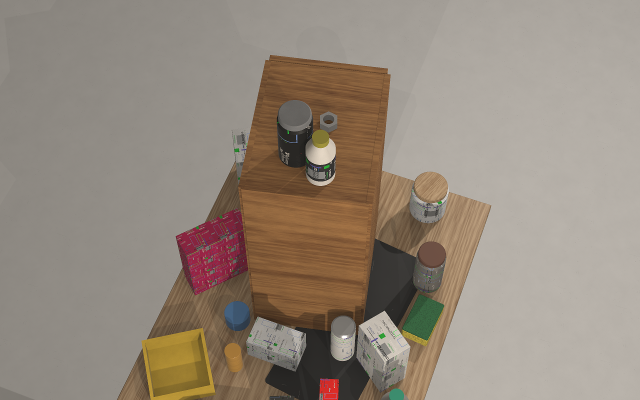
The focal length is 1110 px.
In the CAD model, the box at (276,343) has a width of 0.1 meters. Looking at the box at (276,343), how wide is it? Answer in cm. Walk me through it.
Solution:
Real span = 10.0 cm (from the question)
There's nothing to calculate: the width is 10.0 cm.
